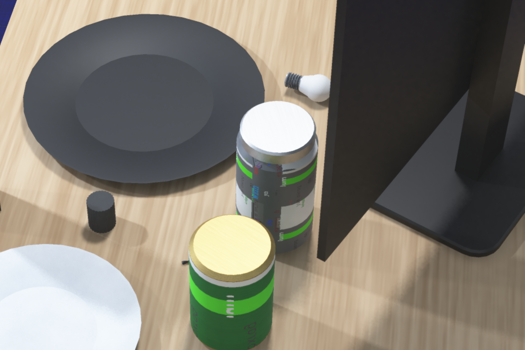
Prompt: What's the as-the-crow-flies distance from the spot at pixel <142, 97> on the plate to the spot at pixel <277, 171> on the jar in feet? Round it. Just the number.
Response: 1

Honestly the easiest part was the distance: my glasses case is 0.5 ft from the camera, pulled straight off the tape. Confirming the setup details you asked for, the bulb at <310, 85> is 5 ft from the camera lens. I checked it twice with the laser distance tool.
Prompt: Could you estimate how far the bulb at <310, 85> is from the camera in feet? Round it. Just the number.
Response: 5

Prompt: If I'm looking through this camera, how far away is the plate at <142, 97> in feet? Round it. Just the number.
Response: 5

